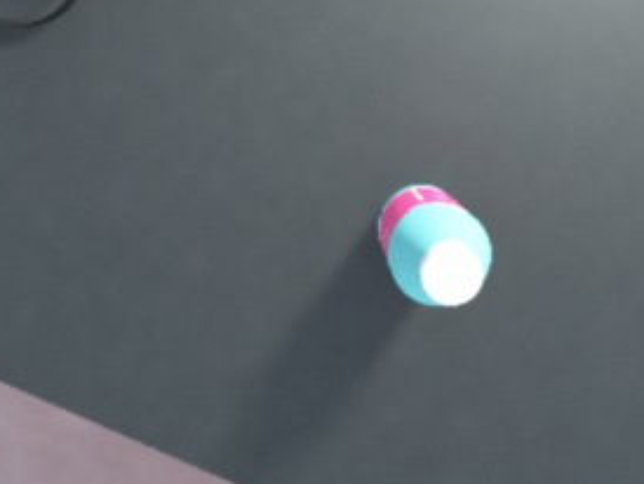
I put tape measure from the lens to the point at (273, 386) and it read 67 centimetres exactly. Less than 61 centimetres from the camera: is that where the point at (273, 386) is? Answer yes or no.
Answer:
no
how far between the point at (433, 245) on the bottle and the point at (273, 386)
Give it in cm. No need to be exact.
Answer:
24
